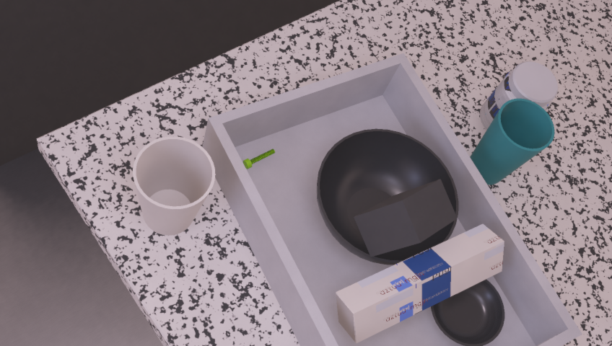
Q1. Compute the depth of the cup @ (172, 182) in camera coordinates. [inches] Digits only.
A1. 33.3

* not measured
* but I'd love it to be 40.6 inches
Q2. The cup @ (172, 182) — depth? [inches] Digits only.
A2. 33.3

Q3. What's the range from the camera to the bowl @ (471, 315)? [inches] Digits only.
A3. 34

